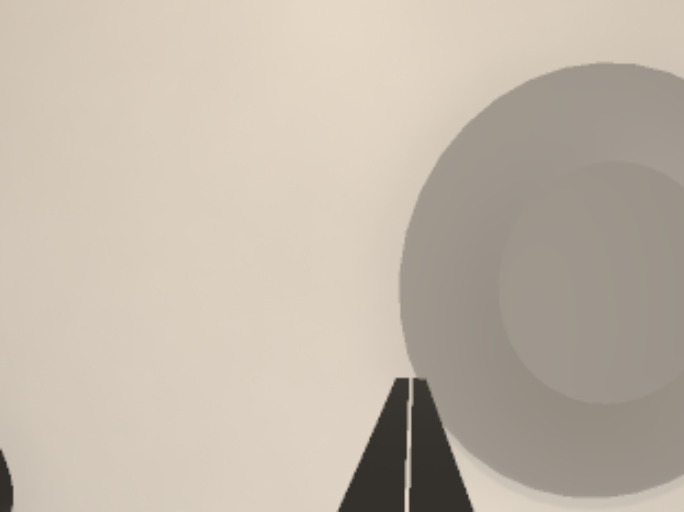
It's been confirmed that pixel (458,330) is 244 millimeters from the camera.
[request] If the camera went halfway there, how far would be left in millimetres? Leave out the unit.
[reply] 122
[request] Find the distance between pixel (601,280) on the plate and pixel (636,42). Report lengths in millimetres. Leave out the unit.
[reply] 131
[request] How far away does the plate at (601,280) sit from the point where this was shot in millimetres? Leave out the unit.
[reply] 241
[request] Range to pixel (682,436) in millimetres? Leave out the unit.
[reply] 226
